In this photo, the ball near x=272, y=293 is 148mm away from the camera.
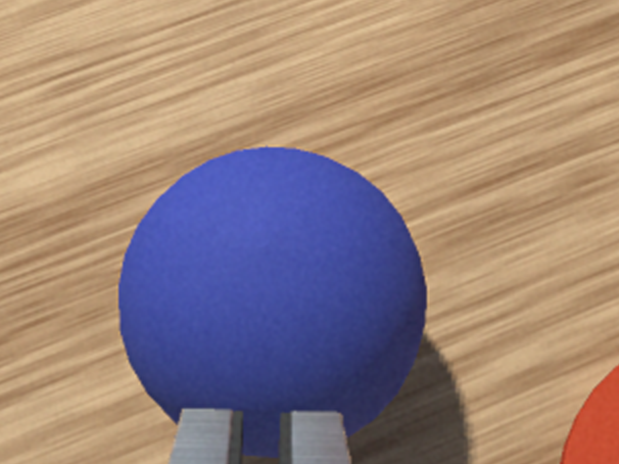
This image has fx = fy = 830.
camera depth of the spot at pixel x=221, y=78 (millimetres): 245
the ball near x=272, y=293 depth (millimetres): 148
